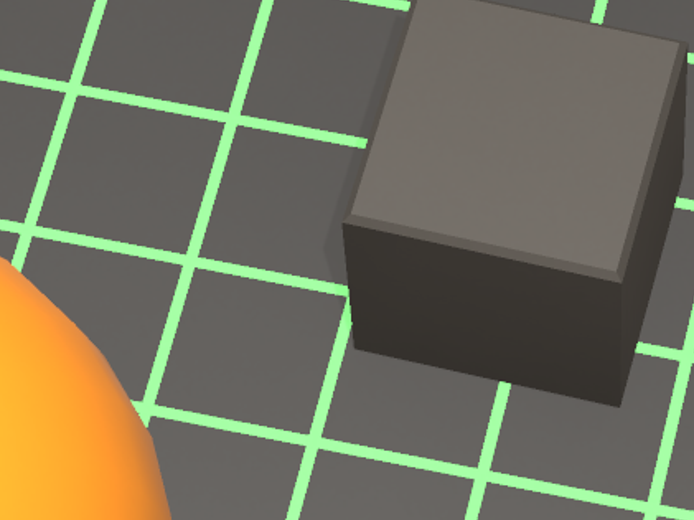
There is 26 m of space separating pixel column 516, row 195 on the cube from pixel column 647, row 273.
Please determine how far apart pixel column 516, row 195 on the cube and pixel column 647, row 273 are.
About 26 mm, going by the photo. Is 26 m a typo?
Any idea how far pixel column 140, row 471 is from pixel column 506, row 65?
73 mm
